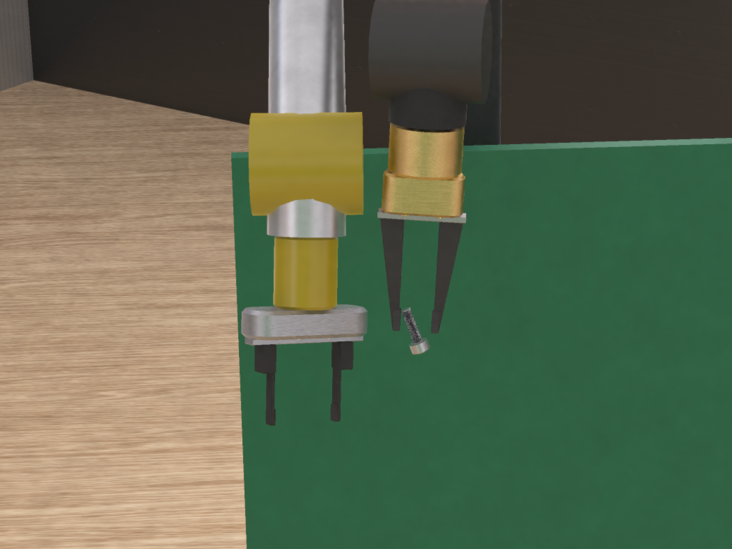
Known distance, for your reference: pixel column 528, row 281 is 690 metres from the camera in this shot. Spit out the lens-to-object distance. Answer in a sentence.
I think there's been a mix-up: it looks like 2.37 metres, not 690 metres.
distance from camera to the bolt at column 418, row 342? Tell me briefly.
Roughly 2.07 metres.
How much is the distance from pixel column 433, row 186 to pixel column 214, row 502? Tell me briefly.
2.46 metres or so.
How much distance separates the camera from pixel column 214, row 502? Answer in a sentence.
Pixel column 214, row 502 sits about 4.38 metres away.
